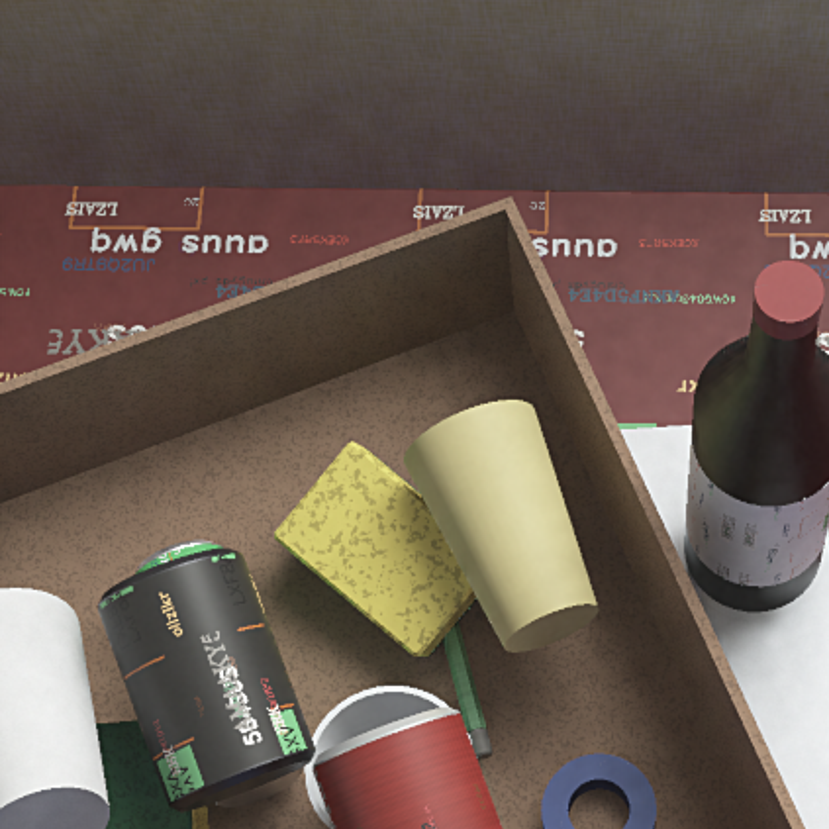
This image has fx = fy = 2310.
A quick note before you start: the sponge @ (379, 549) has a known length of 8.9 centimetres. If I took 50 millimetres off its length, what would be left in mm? 39 millimetres
